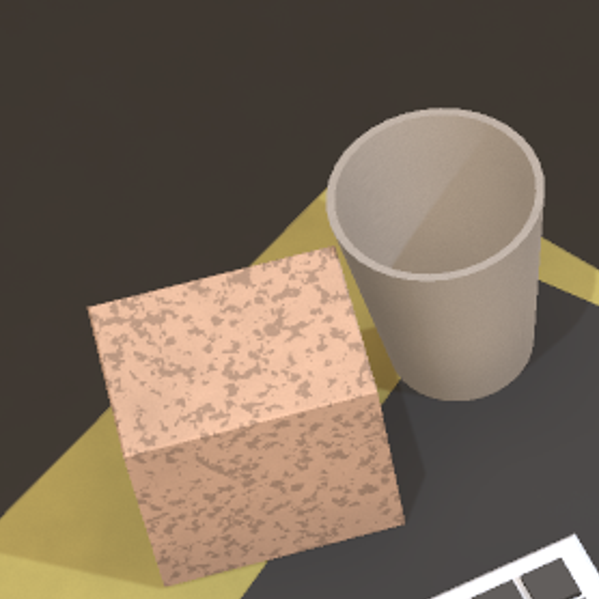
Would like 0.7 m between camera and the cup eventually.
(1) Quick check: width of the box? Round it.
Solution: ~0.1 m
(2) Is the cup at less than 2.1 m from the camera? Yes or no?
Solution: Yes
